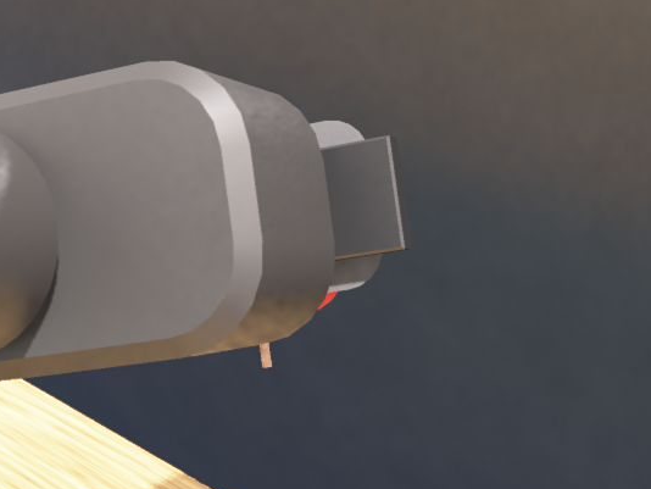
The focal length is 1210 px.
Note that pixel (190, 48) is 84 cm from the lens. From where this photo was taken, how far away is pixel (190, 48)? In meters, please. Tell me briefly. The distance from the camera to pixel (190, 48) is 0.84m.
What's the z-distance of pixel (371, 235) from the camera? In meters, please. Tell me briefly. The camera depth at pixel (371, 235) is 0.261m.
